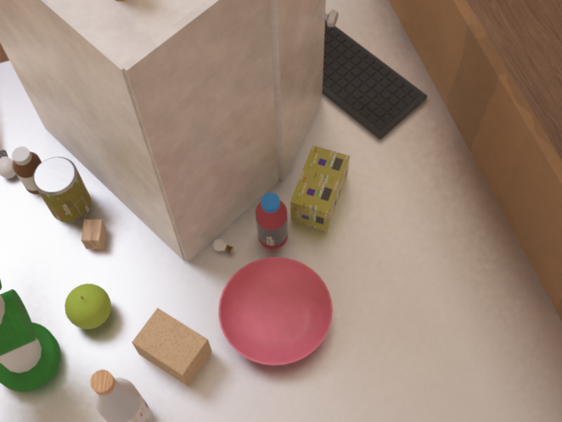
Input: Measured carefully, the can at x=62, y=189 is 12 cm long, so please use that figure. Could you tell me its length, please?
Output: 12 cm.
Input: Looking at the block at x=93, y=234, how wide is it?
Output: 3.6 cm.
